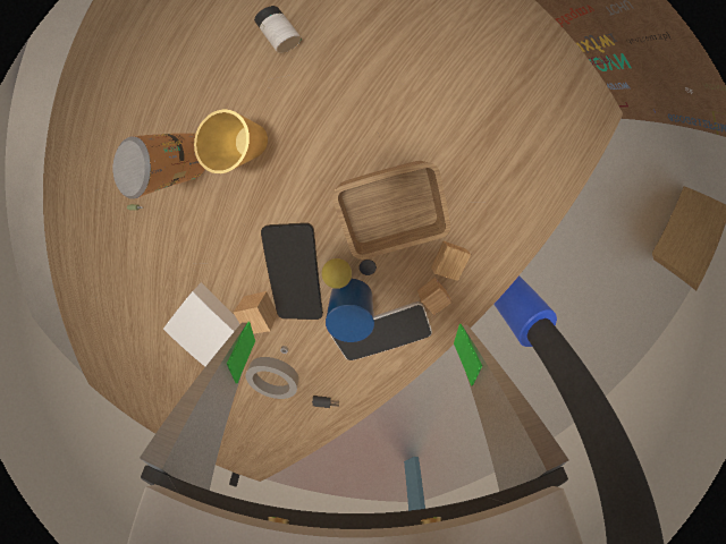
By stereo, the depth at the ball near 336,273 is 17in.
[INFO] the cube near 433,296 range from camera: 18.2in.
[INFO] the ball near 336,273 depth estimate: 17in.
